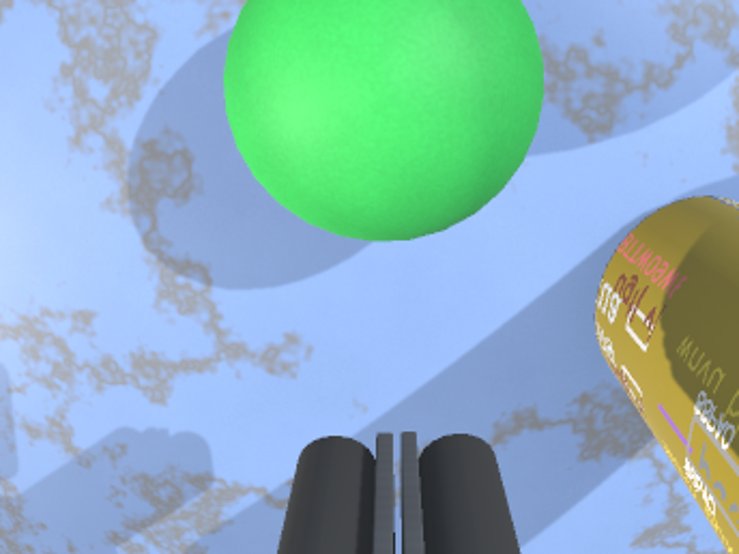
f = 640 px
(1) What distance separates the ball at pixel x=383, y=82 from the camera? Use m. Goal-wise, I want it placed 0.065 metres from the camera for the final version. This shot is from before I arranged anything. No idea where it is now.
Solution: about 0.081 metres
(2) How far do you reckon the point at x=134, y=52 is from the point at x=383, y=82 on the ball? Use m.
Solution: about 0.081 metres
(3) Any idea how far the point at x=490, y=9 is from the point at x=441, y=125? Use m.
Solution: about 0.019 metres
